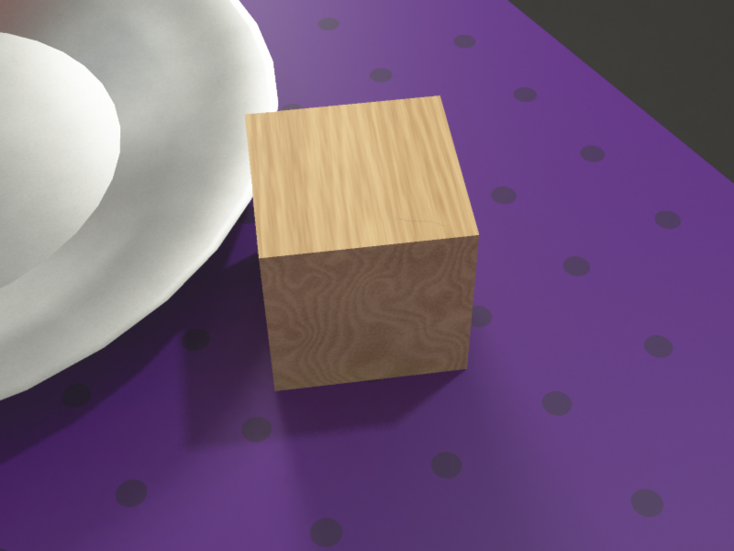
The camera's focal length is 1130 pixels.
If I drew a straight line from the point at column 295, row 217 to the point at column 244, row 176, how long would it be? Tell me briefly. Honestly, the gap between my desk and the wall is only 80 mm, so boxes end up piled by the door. Straight line: 62 mm.
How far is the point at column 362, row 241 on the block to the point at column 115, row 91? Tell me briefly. Looks like 154 mm.
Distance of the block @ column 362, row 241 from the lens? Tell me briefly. Roughly 273 mm.
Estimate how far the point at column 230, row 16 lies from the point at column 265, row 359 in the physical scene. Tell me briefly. About 135 mm.
